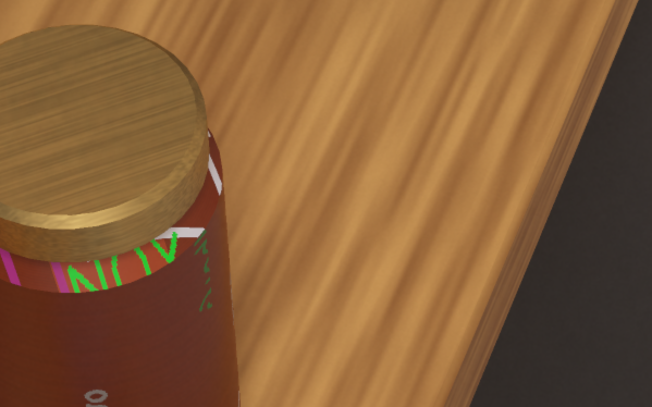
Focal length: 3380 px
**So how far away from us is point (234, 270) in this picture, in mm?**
839

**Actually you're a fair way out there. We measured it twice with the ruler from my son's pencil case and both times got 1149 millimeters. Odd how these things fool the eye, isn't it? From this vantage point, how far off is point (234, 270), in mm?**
1149

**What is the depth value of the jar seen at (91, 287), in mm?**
961

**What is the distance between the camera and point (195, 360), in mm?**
1011

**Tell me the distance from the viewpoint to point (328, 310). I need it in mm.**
1137

